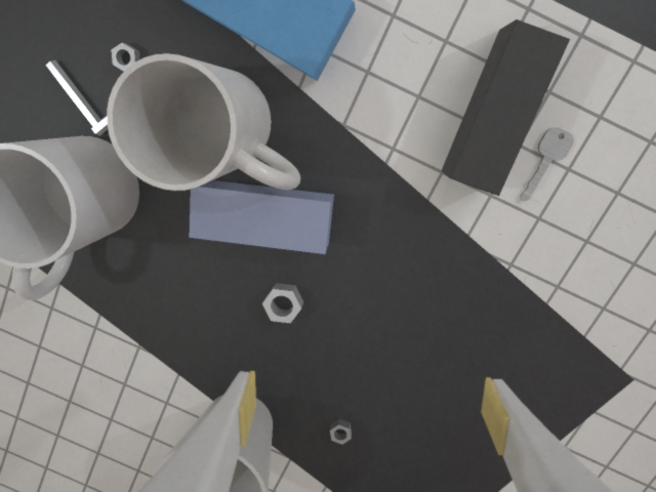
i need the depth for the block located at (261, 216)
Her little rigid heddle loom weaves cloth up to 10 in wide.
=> 13.2 in
